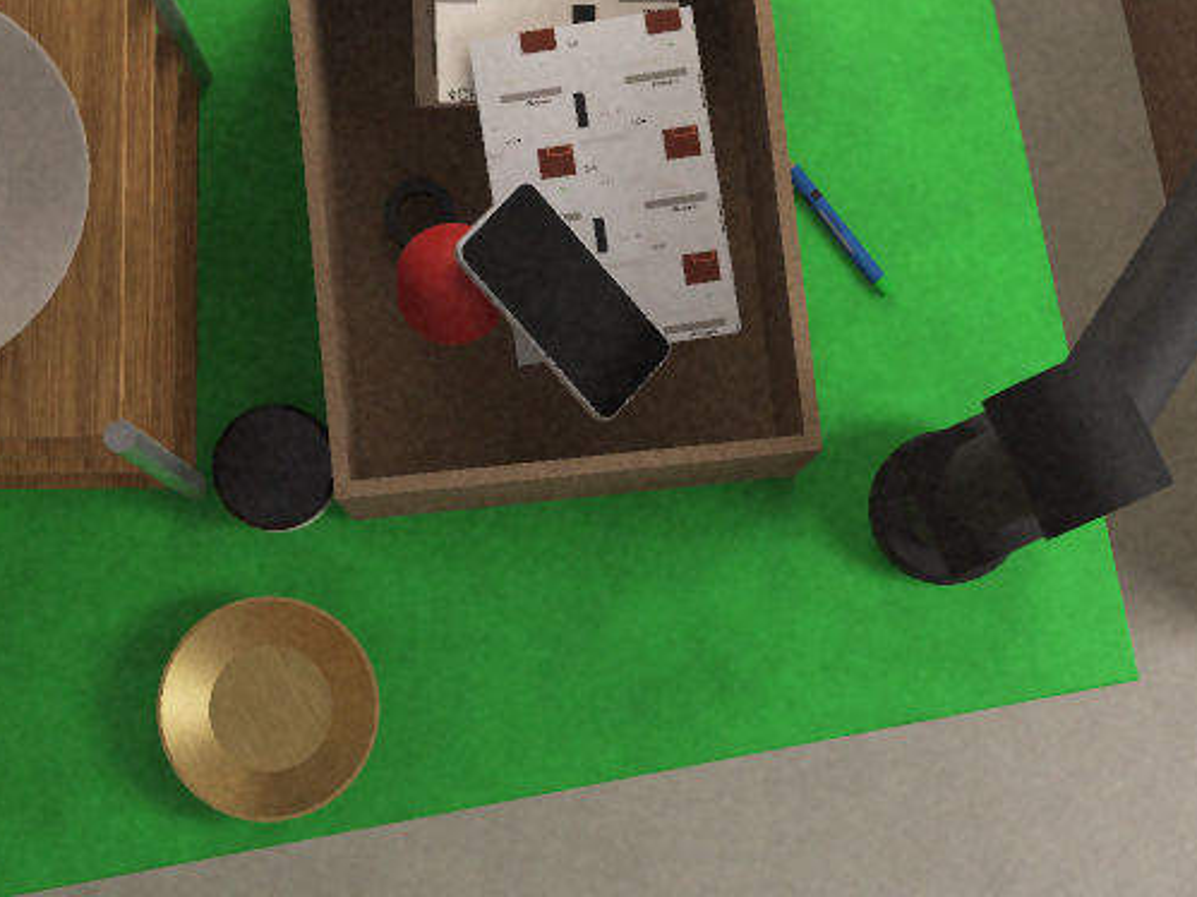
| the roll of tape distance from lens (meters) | 2.24 |
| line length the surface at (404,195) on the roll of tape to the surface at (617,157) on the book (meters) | 0.2 |
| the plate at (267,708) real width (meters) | 0.15 |
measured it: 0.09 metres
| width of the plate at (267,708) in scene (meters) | 0.09 |
